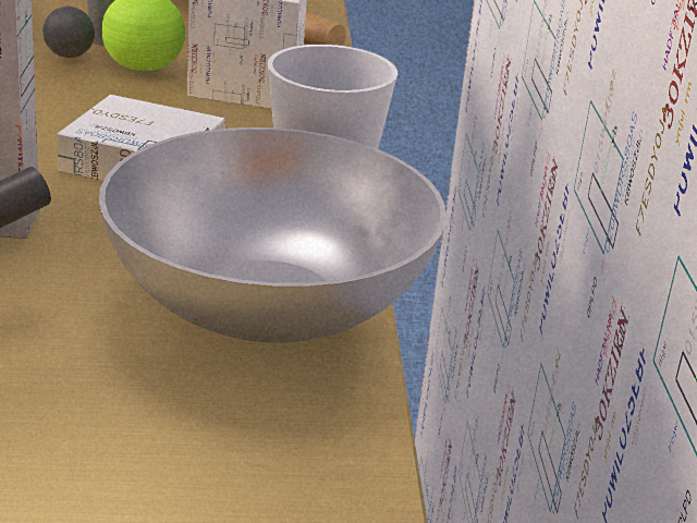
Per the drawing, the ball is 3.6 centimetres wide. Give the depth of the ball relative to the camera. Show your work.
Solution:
True size ~ 3.6 cm (your figure)
Edges: (43, 32), (94, 32)
Apparent size = 94 - 43 = 51 px
Focal length ~ 1270 px
Depth = focal length * true size / apparent size = 1270 * 3.6 / 51 = 89.6 cm
